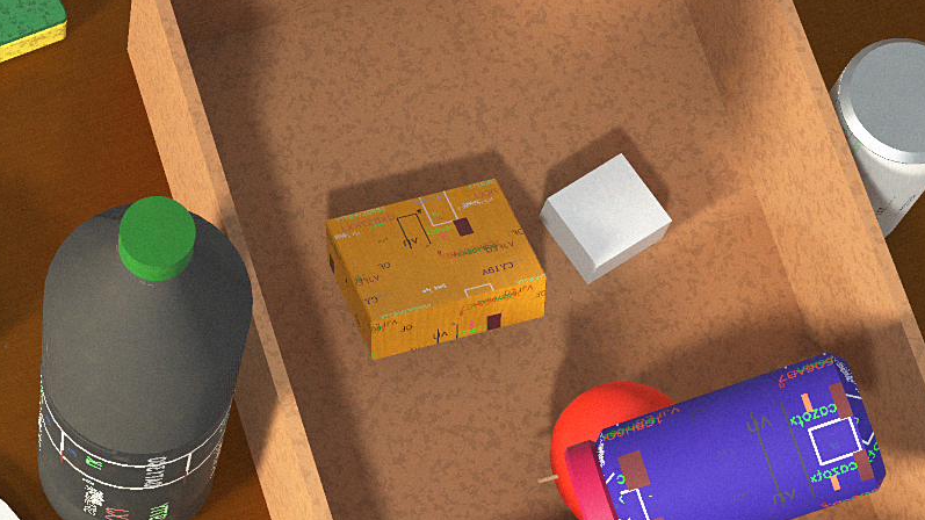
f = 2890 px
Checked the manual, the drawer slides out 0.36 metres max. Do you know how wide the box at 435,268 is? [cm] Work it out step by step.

Depth ~ 143.0 cm
Endpoints: (341, 292), (529, 243)
Span in the image = sqrt((529 - 341)**2 + (292 - 243)**2) = 194 px
Actual span = depth * span in the image / focal length = 143.0 * 194 / 2890 = 9.6 cm
